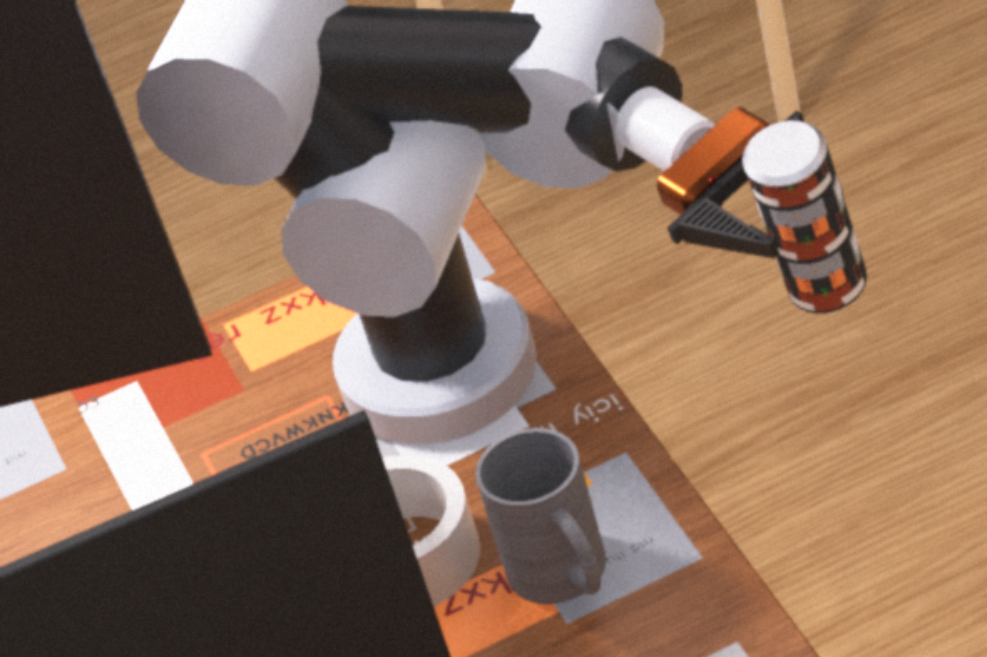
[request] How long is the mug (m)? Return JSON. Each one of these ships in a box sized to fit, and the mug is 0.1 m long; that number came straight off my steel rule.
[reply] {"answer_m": 0.1}
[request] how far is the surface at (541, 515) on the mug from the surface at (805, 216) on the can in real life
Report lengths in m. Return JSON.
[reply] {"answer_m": 0.2}
